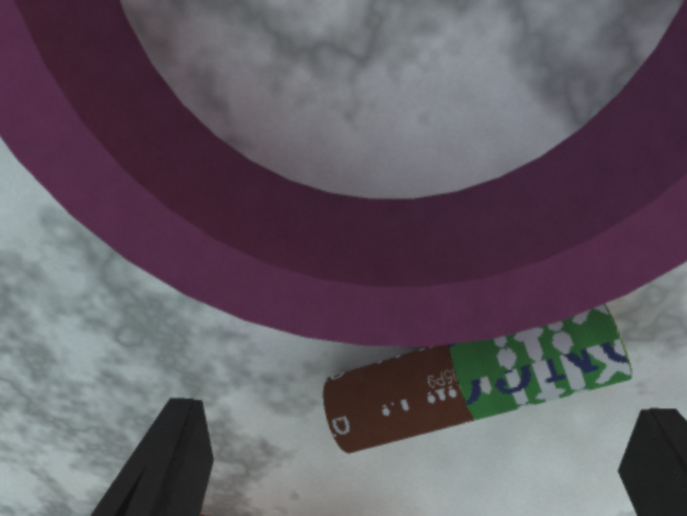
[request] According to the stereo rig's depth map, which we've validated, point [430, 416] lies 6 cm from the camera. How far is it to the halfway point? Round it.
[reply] 3 cm.
